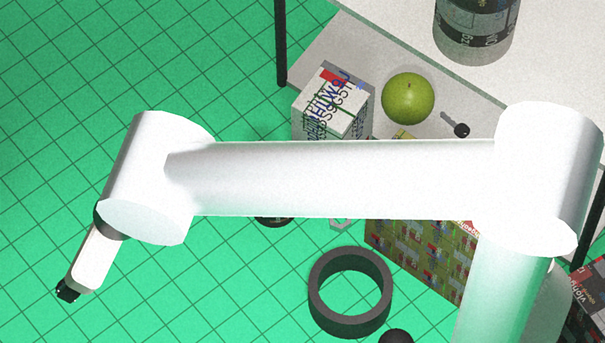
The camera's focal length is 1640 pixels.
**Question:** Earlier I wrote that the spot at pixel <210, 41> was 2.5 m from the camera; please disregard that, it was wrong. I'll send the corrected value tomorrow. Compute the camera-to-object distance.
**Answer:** 2.08 m

